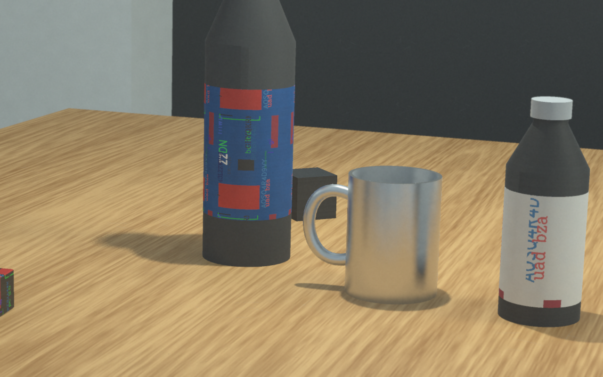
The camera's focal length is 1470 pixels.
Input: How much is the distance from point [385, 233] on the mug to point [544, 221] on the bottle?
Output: 12.6 cm
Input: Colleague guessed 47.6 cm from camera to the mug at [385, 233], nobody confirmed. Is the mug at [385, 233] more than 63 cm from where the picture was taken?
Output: Yes
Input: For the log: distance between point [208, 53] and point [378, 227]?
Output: 21.7 cm
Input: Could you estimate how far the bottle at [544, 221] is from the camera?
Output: 107.4 cm
